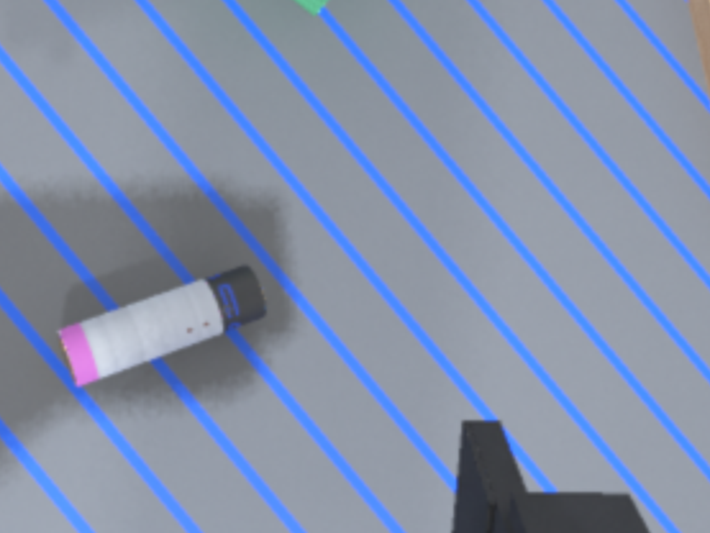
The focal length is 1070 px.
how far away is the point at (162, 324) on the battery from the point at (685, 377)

151 mm

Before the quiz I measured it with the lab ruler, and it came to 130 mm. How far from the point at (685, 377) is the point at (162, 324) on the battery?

130 mm

